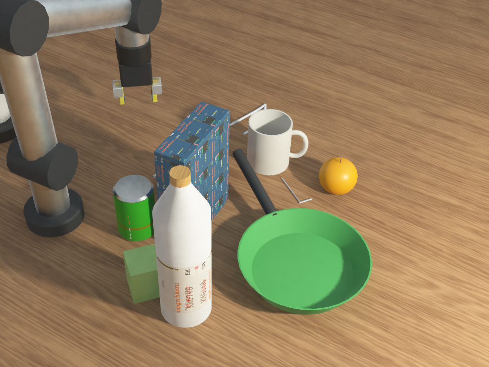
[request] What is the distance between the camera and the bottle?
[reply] 100.5 centimetres
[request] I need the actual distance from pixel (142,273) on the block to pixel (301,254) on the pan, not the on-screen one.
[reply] 30.7 centimetres
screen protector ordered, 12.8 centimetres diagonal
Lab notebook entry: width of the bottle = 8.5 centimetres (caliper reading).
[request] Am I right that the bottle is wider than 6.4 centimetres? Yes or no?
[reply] yes
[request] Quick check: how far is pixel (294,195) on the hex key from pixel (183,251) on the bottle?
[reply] 42.5 centimetres
